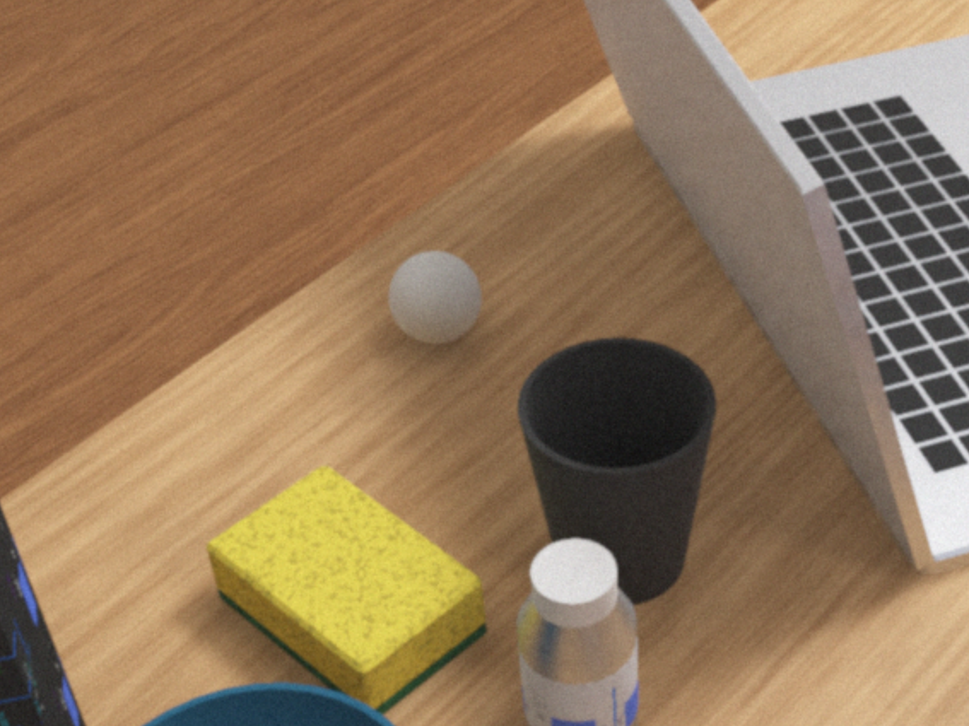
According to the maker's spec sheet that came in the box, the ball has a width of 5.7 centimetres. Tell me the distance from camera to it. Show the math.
Real size ≈ 5.7 cm (from the question)
Opposite edges: (402, 265), (468, 330)
Size in the image = √((468 - 402)² + (330 - 265)²) = 93 px
Focal length ≈ 1790 px
Depth = focal length · real size / size in the image = 1790 · 5.7 / 93 = 109.7 cm
